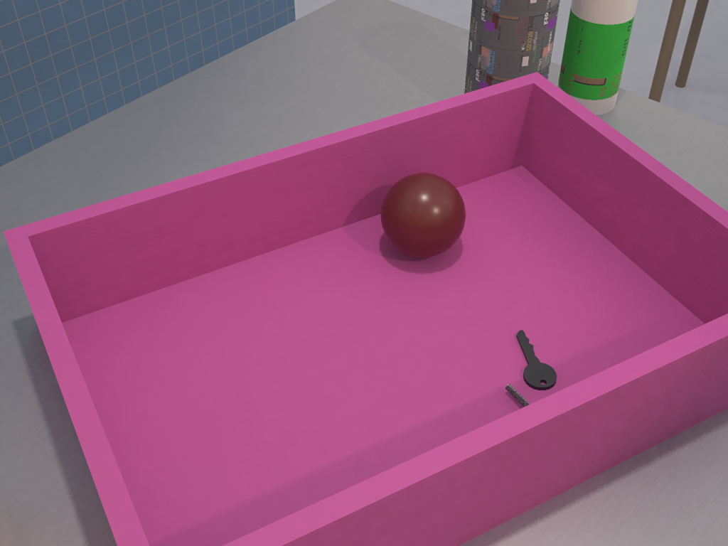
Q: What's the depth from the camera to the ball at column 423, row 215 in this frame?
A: around 21.8 inches
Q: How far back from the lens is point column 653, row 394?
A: around 17.3 inches
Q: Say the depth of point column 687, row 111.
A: around 89.9 inches
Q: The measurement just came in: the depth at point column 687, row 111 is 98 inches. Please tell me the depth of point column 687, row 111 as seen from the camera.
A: 98 inches
